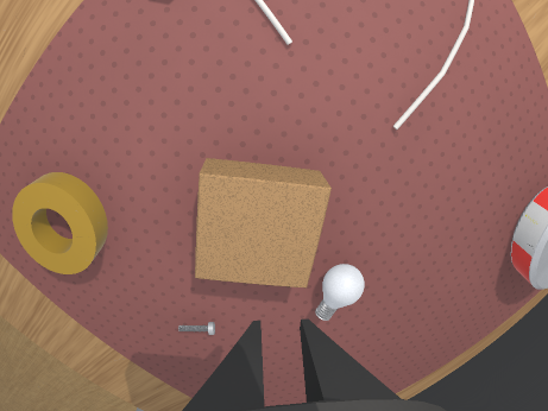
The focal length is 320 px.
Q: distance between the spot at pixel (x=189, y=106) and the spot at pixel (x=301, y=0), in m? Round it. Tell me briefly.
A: About 0.08 m.
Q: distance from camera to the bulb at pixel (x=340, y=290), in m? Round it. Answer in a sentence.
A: It's about 0.18 m away.
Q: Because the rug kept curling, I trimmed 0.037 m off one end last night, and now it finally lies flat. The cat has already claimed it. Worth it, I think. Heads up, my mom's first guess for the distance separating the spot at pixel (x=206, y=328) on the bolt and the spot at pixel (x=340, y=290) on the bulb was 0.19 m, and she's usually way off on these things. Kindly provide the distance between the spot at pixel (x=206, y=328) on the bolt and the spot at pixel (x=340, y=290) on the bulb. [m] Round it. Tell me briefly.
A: About 0.1 m, straight-line.
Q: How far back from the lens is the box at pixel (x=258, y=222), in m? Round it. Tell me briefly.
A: About 0.15 m.
